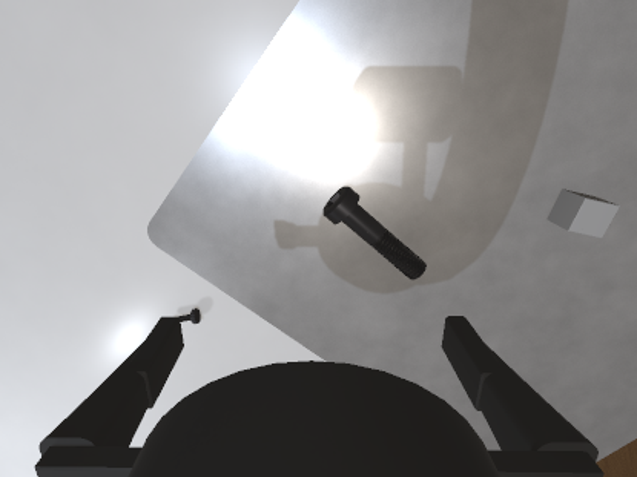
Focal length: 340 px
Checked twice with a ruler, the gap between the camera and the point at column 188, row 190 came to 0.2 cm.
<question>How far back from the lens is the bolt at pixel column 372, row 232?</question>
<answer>27.6 cm</answer>
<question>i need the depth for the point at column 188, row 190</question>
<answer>Roughly 28.7 cm. The 0.2 cm figure must have the wrong number or unit.</answer>
